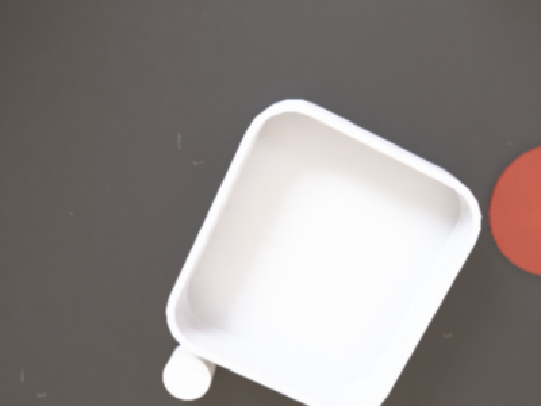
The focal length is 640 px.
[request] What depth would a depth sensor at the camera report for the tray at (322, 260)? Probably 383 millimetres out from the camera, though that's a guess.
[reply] about 441 millimetres
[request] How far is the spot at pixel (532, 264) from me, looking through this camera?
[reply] about 427 millimetres
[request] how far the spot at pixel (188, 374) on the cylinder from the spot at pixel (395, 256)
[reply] about 165 millimetres
